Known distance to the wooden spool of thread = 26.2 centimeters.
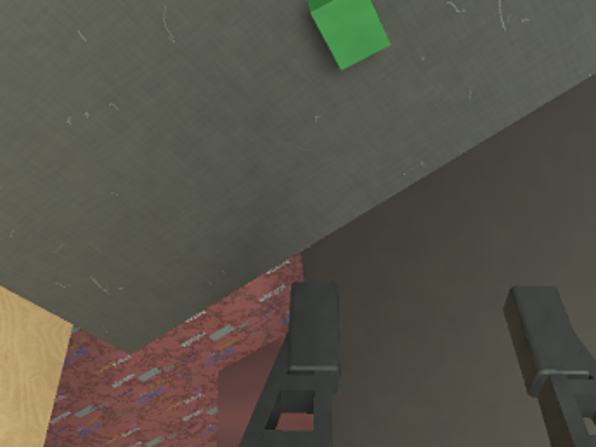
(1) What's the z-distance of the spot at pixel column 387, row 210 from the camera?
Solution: Close to 102.2 centimeters.
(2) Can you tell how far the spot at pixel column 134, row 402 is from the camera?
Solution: I'd estimate 228.1 centimeters.
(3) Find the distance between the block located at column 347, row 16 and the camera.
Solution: I'd say 34.3 centimeters.
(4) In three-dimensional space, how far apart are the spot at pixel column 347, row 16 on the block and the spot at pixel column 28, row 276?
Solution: Close to 35.2 centimeters.
